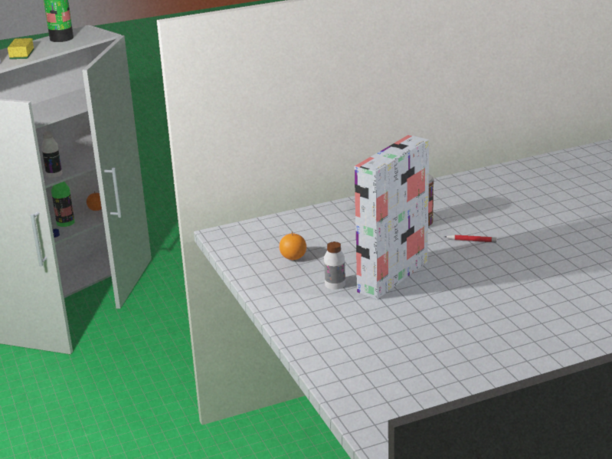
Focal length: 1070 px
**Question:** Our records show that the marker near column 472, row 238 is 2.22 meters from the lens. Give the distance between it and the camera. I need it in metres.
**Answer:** 2.22 meters

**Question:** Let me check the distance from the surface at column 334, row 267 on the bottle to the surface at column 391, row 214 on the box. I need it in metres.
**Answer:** 0.15 meters

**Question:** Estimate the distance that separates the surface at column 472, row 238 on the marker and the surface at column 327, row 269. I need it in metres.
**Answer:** 0.35 meters

